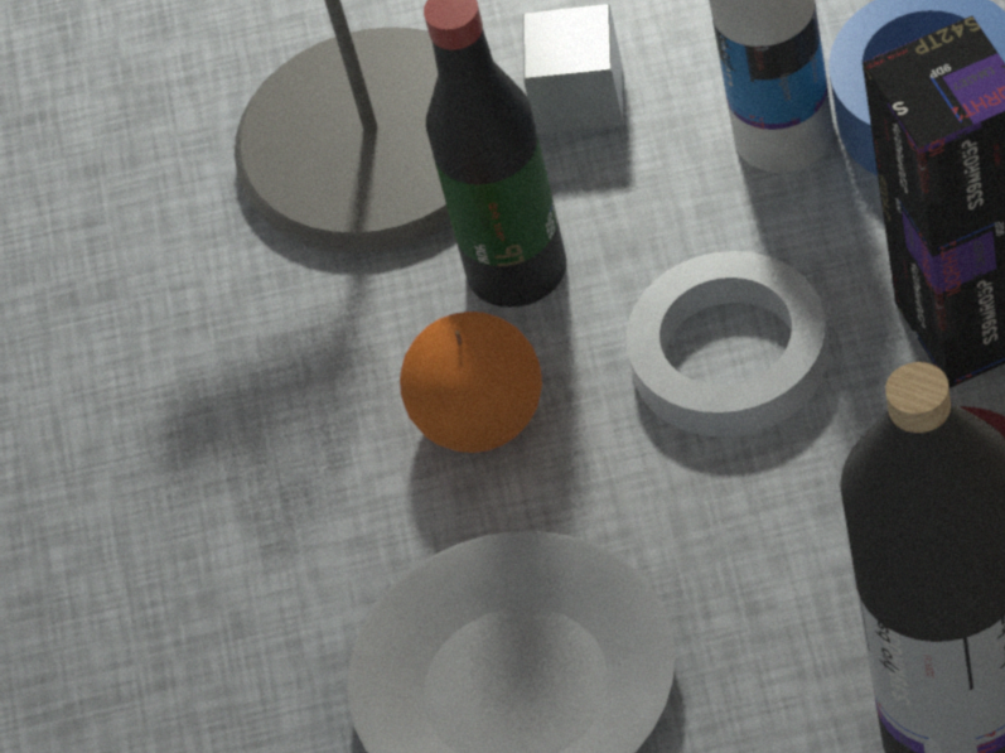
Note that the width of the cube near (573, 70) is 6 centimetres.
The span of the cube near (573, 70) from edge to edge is 6 centimetres.
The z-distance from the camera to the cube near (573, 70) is 263 centimetres.
